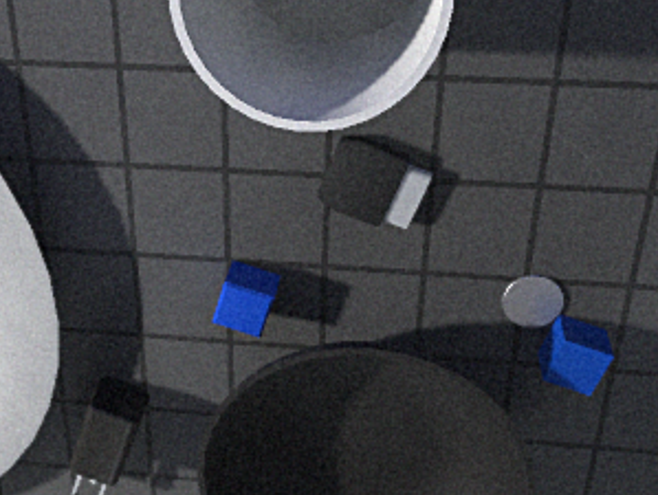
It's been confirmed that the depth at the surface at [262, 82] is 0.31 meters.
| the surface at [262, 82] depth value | 0.31 meters |
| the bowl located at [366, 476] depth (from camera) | 0.46 meters |
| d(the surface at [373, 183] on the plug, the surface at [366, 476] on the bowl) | 0.15 meters |
